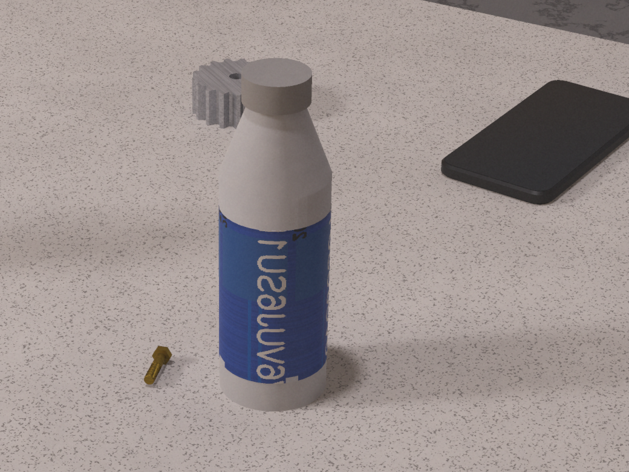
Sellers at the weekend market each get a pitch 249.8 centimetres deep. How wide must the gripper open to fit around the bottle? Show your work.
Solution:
Depth ≈ 81.8 cm
Opposite edges: (219, 233), (330, 235)
Apparent span = √((330 − 219)² + (235 − 233)²) = 111 px
Focal length ≈ 1880 px
True span = depth × apparent span ÷ focal length = 81.8 × 111 ÷ 1880 = 4.8 cm
